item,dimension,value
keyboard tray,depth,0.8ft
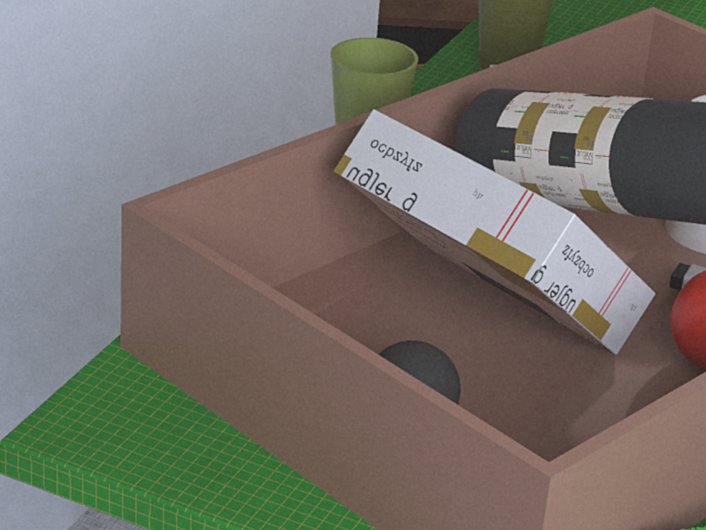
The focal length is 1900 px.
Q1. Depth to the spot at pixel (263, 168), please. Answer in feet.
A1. 4.6ft

